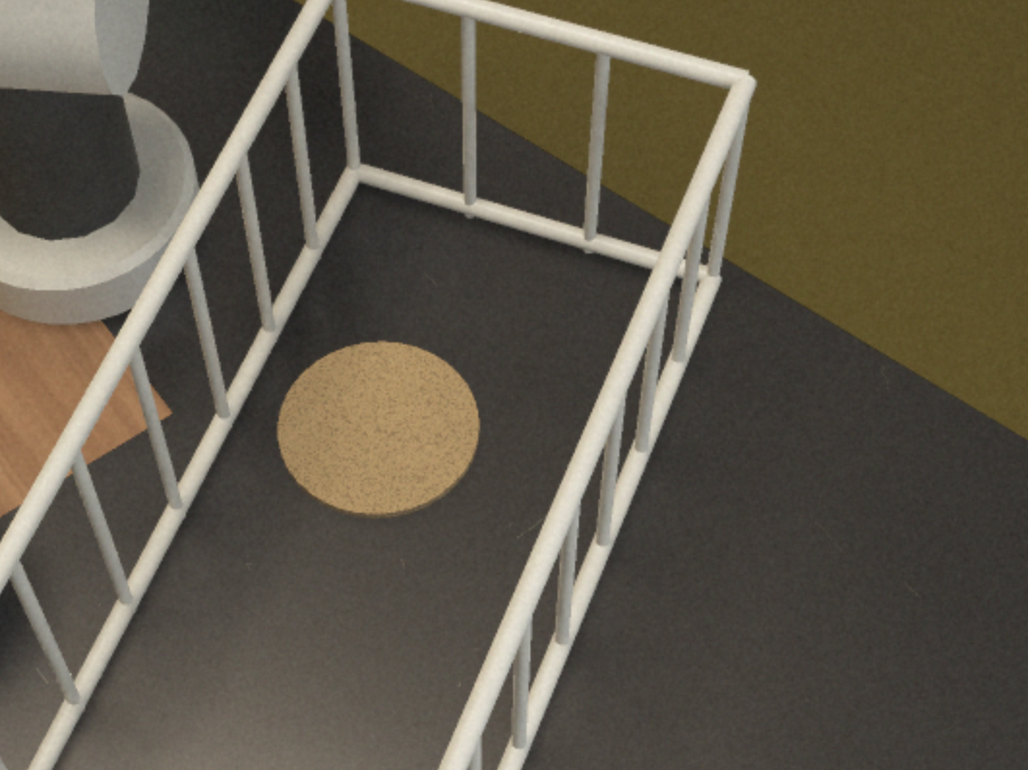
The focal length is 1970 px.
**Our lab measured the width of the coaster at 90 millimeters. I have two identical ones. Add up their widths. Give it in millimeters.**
180 millimeters

